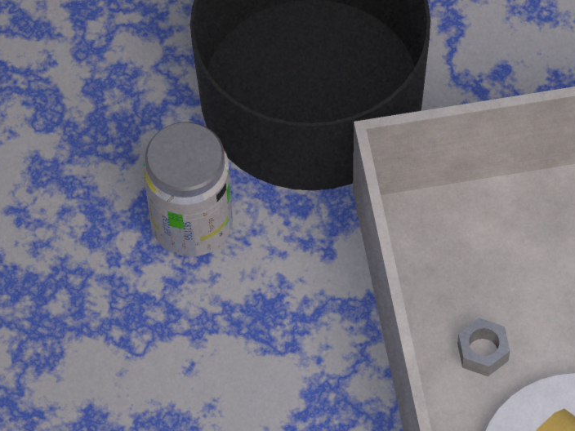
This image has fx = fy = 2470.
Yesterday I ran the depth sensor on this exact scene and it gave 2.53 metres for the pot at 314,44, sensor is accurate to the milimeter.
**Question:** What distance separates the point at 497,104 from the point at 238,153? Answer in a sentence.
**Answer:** I get 0.27 metres.

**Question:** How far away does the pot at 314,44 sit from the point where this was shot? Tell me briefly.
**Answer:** 2.53 metres, going by the figure you gave.

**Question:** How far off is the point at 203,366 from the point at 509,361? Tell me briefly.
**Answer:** 0.29 metres

